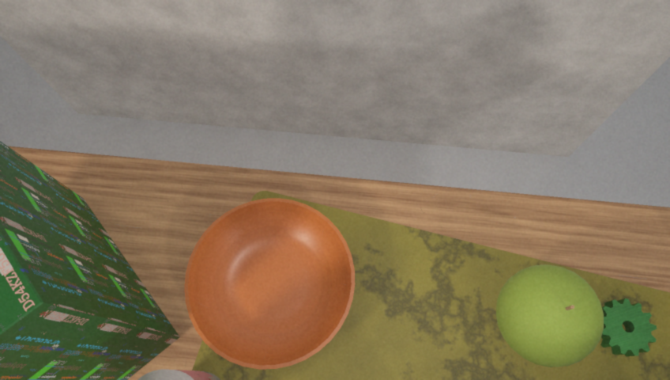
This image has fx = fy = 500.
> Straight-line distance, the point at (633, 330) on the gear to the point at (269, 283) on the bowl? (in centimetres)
roughly 31.4 cm
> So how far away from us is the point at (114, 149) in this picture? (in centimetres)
roughly 117.5 cm
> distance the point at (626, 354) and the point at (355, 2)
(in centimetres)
roughly 57.7 cm
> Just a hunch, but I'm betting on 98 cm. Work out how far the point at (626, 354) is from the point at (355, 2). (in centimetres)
roughly 57.7 cm
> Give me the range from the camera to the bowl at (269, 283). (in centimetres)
roughly 44.9 cm
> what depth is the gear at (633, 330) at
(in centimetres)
roughly 42 cm
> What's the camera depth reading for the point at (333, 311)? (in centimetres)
roughly 42.6 cm
